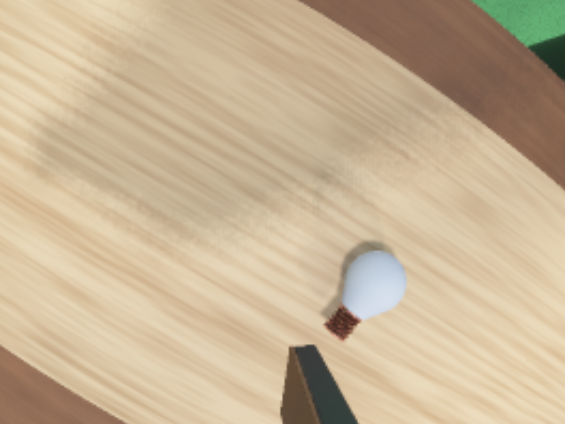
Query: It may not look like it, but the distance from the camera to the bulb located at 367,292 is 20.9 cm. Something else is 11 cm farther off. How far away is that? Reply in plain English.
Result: Going by the figure you gave, it's 31.9 cm.
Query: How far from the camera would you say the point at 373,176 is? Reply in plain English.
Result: Depth: 22.9 cm.
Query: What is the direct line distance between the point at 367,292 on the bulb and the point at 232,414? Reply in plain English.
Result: 9.1 cm
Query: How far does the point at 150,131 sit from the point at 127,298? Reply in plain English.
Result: Straight line: 7.7 cm.
